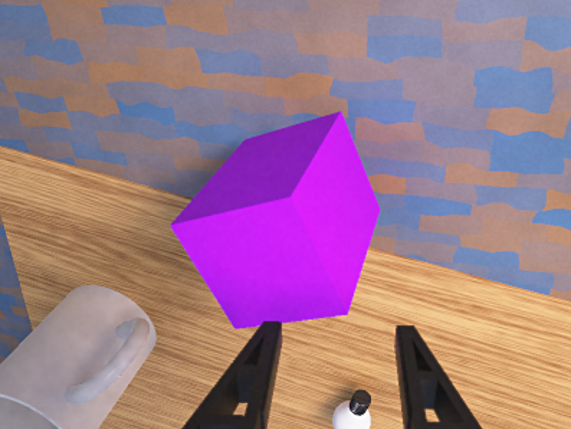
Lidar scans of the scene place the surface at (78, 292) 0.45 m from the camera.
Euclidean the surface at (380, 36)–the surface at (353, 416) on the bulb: 0.287 m
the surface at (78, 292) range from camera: 0.45 m
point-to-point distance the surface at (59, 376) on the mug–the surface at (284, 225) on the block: 0.244 m
